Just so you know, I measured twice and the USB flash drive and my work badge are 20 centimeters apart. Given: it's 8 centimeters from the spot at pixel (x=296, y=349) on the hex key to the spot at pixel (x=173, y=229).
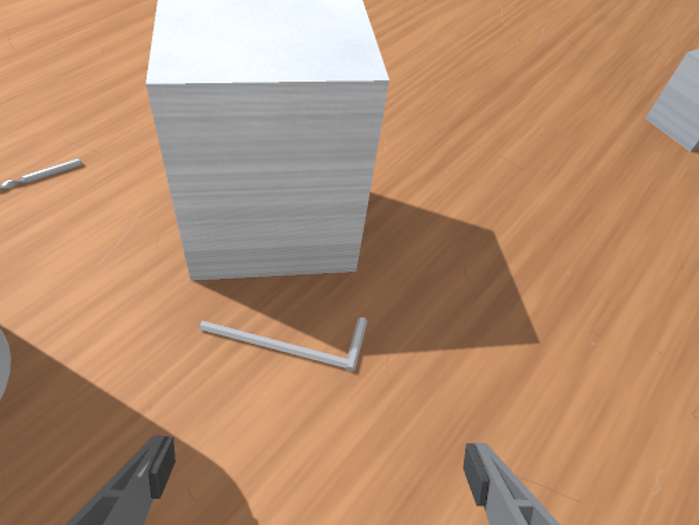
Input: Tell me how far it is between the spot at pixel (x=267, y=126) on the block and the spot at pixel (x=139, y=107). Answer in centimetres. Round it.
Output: 15
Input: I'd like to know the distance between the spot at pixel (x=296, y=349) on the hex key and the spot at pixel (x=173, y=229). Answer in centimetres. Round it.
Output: 8
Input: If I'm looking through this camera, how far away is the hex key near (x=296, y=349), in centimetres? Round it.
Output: 19
